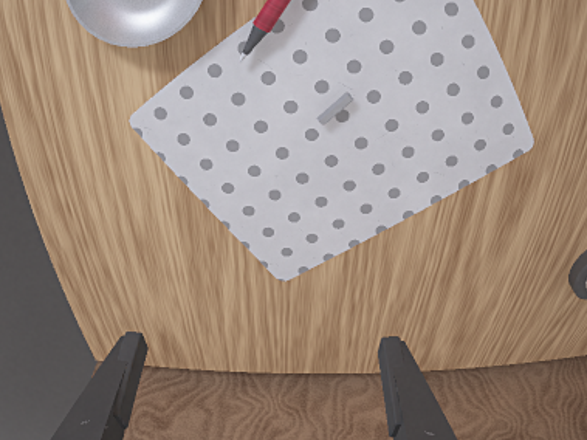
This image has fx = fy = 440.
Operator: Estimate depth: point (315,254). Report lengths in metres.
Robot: 0.48 meters
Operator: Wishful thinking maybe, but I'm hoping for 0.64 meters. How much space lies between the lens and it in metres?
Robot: 0.48 meters
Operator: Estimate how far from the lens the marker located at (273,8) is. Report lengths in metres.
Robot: 0.31 meters
